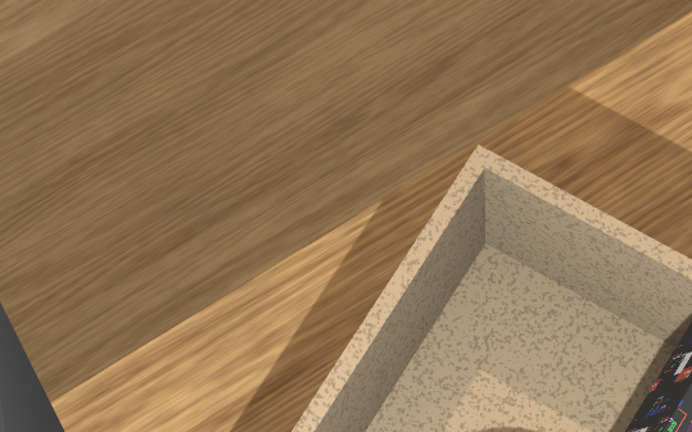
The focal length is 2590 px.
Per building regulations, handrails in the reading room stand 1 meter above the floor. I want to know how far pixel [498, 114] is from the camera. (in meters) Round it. 2.6
